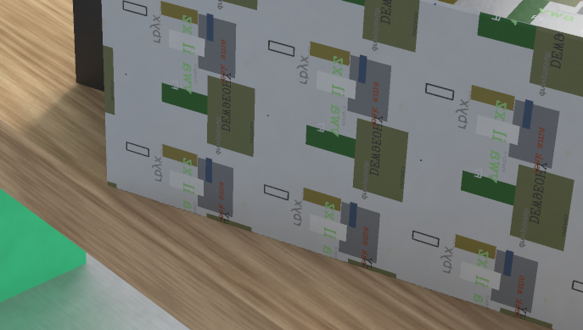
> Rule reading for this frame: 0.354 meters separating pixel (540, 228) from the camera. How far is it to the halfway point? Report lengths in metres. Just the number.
0.177
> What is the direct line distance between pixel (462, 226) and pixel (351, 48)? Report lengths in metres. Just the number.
0.048
